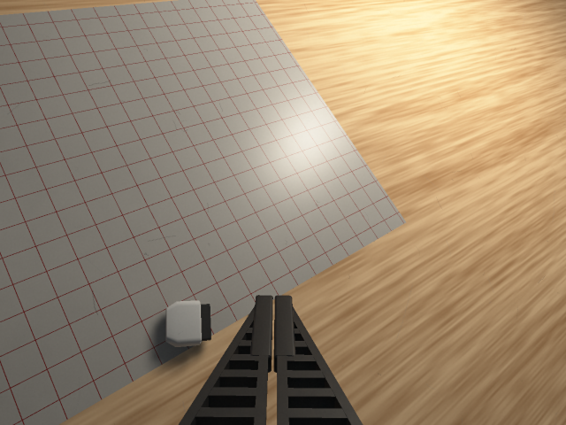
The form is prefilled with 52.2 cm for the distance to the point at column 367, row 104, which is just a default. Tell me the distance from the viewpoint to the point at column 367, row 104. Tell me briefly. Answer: Its depth is about 39.7 cm.
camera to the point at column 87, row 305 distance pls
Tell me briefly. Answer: 23 cm.
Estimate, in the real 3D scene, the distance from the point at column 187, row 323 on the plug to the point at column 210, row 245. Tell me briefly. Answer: It's about 5.9 cm.
